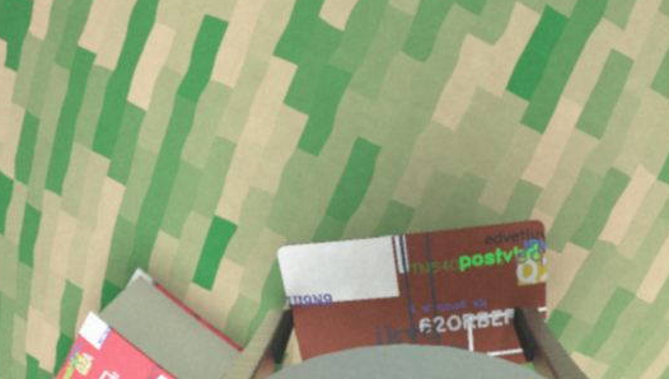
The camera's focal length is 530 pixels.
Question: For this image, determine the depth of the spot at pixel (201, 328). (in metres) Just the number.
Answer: 0.181

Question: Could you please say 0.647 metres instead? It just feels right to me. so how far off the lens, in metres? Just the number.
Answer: 0.181

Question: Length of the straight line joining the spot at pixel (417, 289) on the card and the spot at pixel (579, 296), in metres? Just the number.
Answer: 0.055

